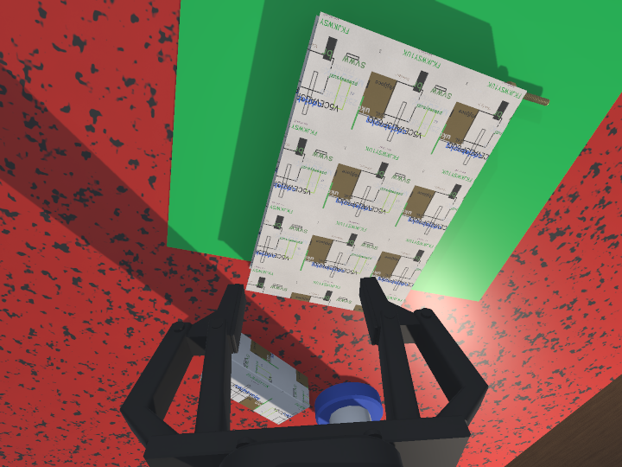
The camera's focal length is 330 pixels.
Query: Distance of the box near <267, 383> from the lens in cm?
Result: 35.1 cm
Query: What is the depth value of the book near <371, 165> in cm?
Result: 23.9 cm
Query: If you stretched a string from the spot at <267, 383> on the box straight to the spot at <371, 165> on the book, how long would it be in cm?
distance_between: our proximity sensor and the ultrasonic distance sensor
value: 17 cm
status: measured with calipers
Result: 25.5 cm
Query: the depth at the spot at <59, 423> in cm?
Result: 42.8 cm
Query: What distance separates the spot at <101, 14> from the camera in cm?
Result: 21.1 cm
